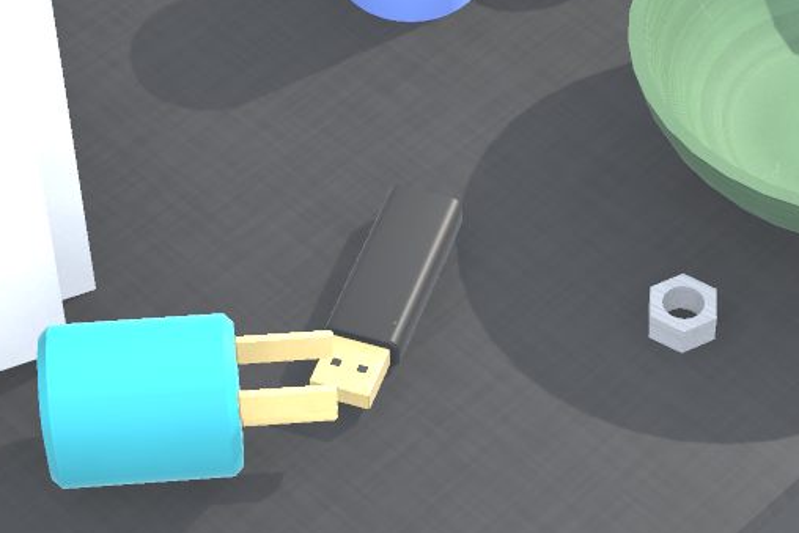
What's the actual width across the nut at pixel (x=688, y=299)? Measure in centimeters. 1.3
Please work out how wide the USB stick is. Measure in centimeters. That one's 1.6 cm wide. 1.6
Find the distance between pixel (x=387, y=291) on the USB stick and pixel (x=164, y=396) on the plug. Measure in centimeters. 6.2
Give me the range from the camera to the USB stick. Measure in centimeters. 57.4
